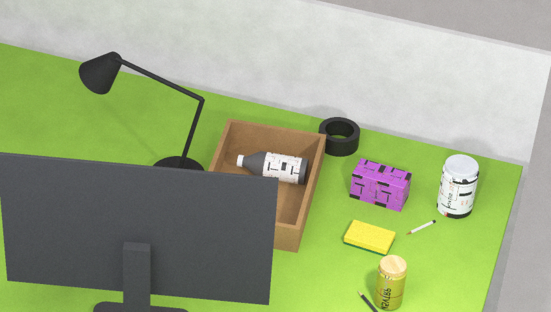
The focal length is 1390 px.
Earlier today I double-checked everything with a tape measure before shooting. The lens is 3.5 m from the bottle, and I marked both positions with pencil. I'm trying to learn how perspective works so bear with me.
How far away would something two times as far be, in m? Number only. 7
